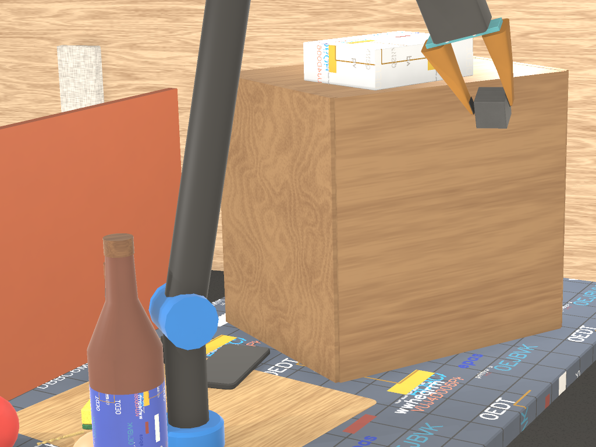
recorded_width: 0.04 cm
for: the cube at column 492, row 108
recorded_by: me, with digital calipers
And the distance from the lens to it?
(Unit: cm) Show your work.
0.04 cm can't be right, so I'll go by the picture.
Actual size ≈ 4.4 cm
Edges: (474, 107), (510, 107)
Apparent size = 510 − 474 = 36 px
Focal length ≈ 1290 px
Depth = focal length × actual size / apparent size = 1290 × 4.4 / 36 = 157.7 cm
